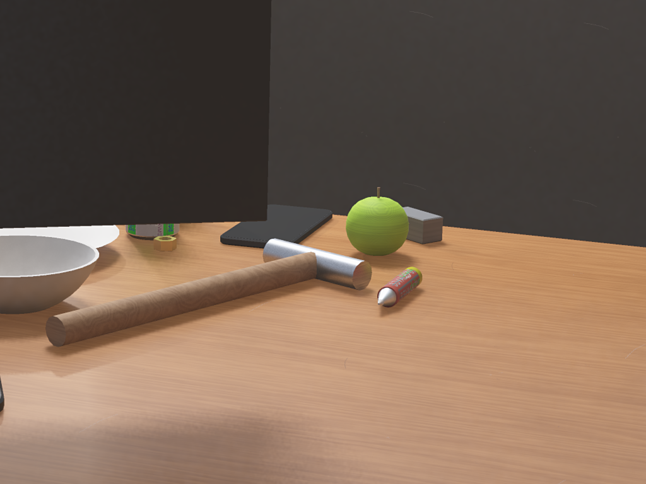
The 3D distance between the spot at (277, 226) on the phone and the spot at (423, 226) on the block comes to 0.15 meters.
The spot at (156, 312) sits 1.48 meters from the camera.
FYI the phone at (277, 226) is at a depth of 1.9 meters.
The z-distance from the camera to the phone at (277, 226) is 1.9 meters.
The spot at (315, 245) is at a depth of 1.86 meters.
